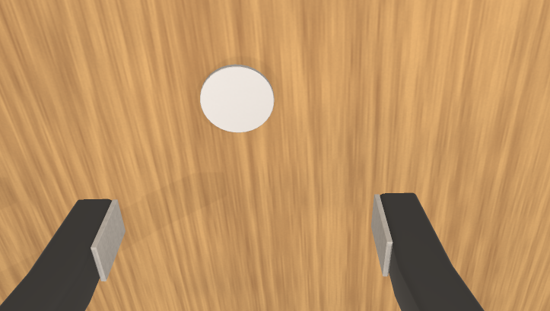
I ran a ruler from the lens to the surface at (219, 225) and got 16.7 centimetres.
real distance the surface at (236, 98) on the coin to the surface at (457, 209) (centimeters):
8.4
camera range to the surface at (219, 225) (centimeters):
16.7
